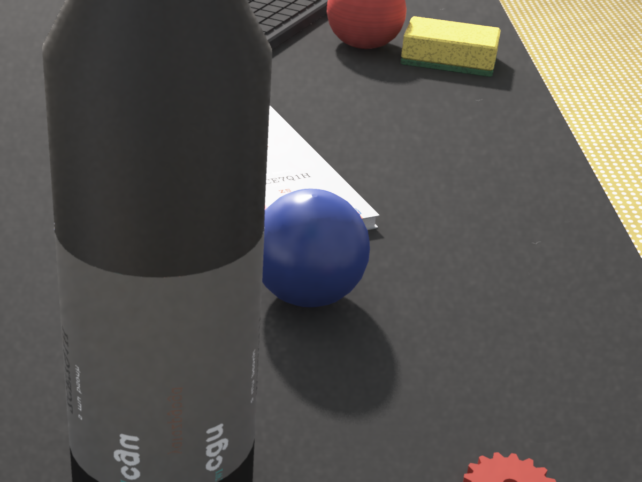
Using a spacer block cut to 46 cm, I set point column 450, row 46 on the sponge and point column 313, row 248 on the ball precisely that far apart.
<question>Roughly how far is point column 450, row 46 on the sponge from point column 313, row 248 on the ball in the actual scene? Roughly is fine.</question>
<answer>You said it's 46 cm.</answer>
